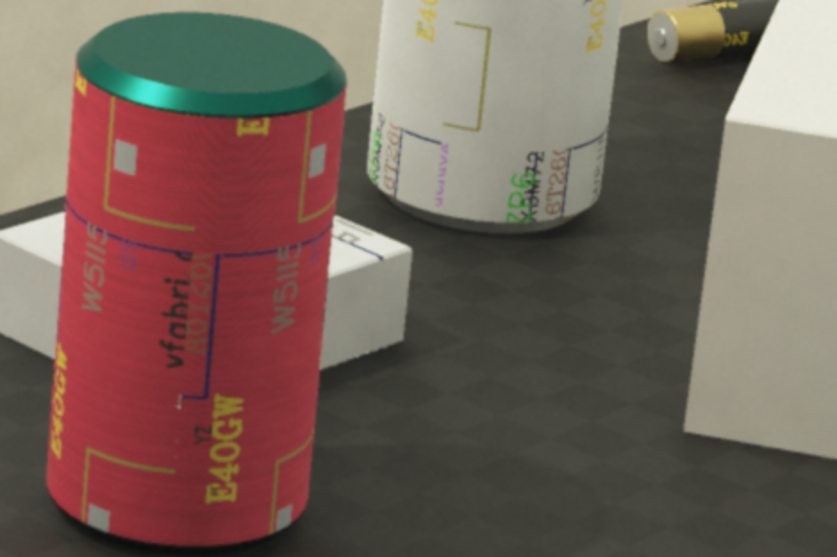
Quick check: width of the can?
0.064 metres
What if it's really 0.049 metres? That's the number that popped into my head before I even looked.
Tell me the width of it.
0.064 metres
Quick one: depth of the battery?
1.342 metres
